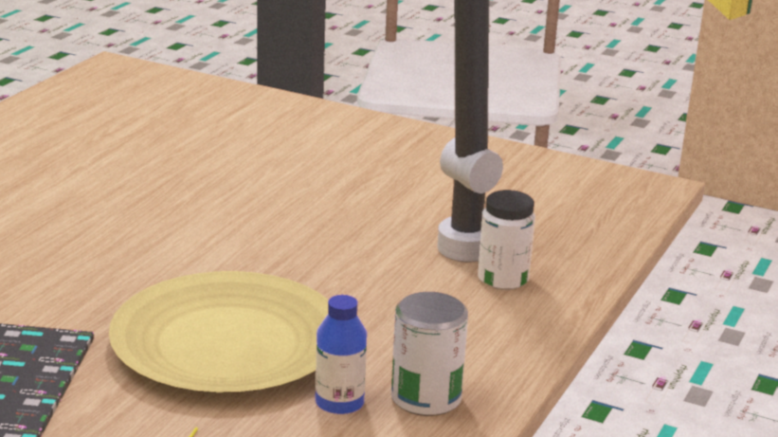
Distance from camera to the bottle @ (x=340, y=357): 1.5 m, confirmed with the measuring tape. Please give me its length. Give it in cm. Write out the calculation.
Distance from the camera = 150.0 cm (as stated)
Edges: (341, 295), (341, 413)
Apparent size = 413 - 295 = 118 px
Focal length ≈ 1430 px
Real size = distance from the camera * apparent size / focal length = 150.0 * 118 / 1430 = 12.4 cm
